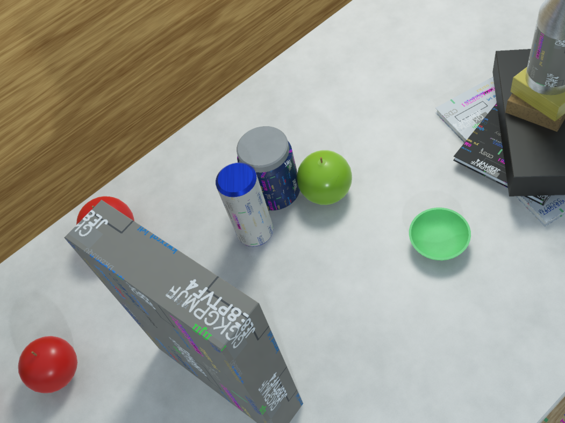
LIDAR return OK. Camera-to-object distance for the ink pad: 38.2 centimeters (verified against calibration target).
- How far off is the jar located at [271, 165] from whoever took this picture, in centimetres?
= 87.5
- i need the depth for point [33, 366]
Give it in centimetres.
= 81.9
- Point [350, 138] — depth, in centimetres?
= 101.3
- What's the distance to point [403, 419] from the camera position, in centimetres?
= 77.7
